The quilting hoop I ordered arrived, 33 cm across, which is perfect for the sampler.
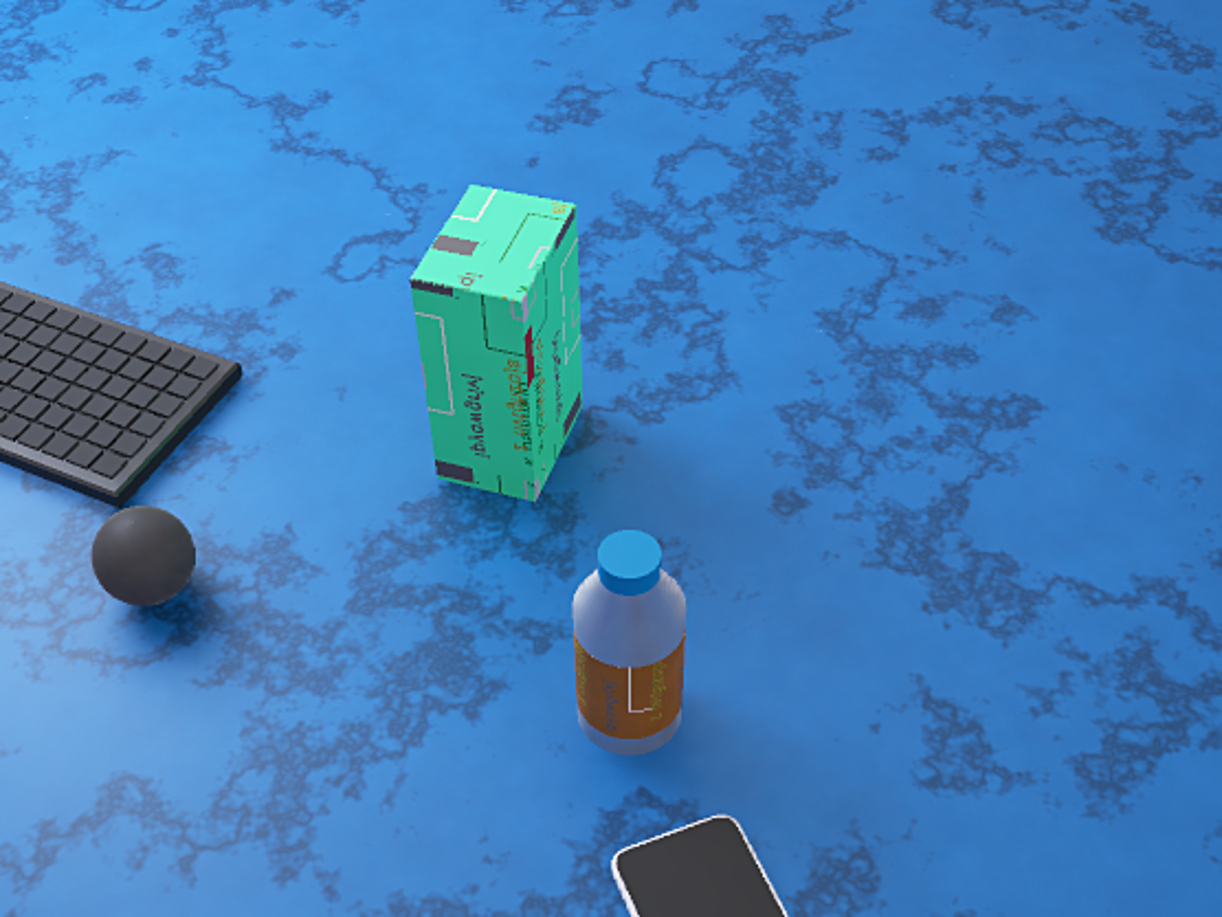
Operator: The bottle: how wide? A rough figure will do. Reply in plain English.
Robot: I'd estimate 5 cm.
